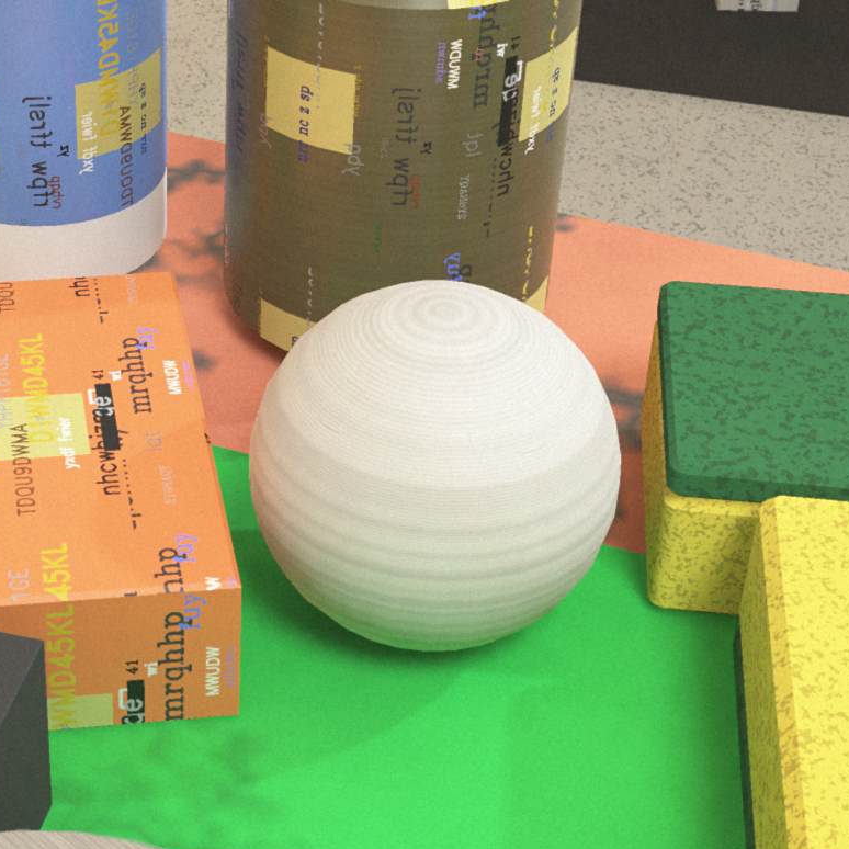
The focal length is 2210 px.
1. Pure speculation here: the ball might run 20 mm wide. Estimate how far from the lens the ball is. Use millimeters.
312 mm.
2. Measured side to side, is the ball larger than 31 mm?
Yes.
